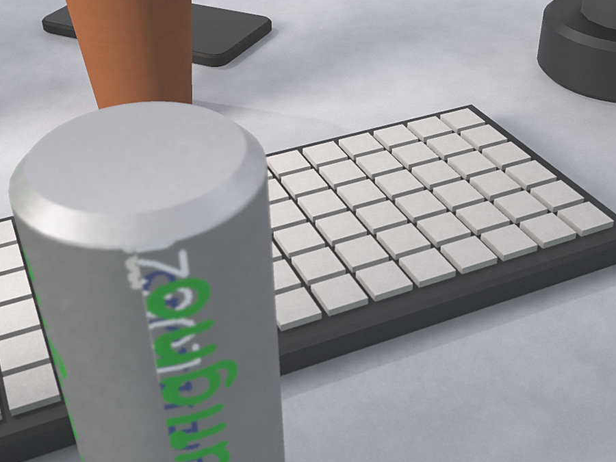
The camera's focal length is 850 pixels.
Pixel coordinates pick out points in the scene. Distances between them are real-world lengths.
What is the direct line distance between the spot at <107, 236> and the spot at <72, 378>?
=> 0.045 meters
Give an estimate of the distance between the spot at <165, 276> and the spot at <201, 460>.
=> 0.054 meters
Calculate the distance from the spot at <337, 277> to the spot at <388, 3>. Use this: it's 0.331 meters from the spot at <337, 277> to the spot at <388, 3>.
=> 0.331 meters
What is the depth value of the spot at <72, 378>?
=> 0.185 meters
